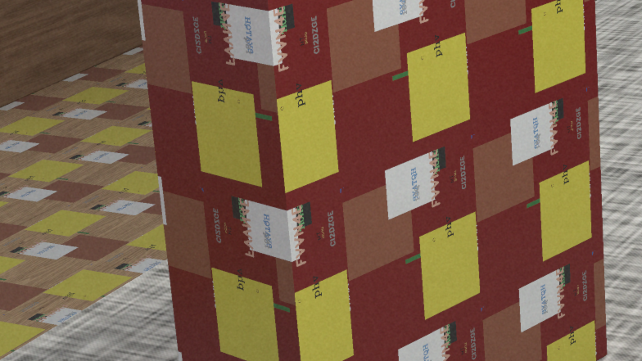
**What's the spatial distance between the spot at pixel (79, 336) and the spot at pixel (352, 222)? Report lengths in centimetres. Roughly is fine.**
22 centimeters

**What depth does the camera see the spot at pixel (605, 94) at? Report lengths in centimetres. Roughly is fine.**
110 centimeters

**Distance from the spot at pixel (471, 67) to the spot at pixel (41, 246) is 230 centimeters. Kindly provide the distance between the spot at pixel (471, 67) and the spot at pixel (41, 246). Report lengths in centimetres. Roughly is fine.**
230 centimeters

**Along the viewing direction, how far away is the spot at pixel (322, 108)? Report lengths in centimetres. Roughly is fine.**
64 centimeters

